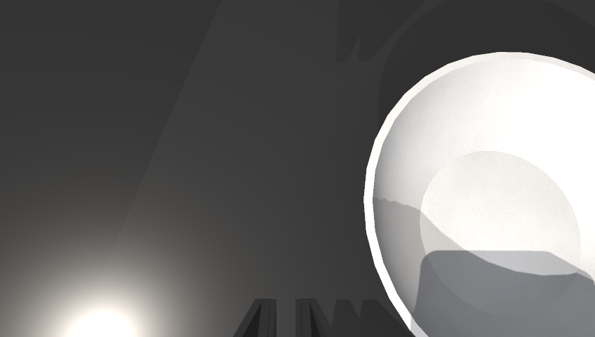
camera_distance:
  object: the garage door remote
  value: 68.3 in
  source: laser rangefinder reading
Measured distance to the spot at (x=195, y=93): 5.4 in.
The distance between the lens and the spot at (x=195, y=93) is 5.4 in.
